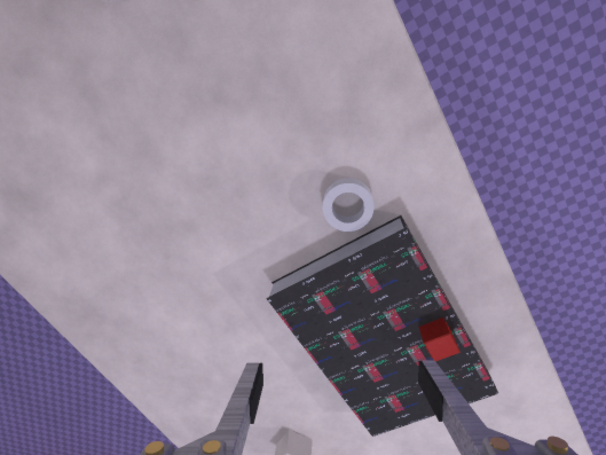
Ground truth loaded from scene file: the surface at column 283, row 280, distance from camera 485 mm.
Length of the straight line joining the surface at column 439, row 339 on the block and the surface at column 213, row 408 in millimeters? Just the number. 395
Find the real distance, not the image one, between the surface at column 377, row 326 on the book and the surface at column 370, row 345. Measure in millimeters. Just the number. 32
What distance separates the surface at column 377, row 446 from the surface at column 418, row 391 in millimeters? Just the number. 180
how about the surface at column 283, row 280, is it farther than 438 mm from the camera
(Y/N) Y.
